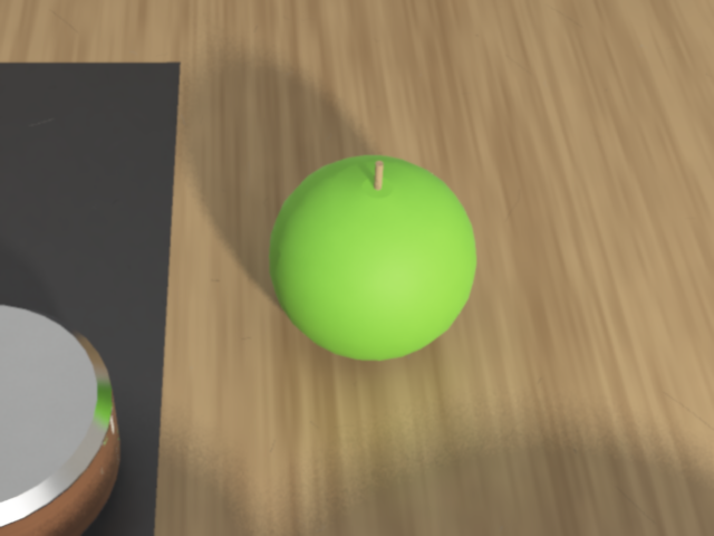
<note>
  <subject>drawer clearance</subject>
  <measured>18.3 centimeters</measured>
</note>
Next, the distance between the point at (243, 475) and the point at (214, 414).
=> Approximately 2.6 centimeters.
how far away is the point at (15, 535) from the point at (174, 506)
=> Approximately 5.4 centimeters.
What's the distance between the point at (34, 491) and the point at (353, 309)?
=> Approximately 11 centimeters.
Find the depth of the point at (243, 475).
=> Approximately 40.5 centimeters.
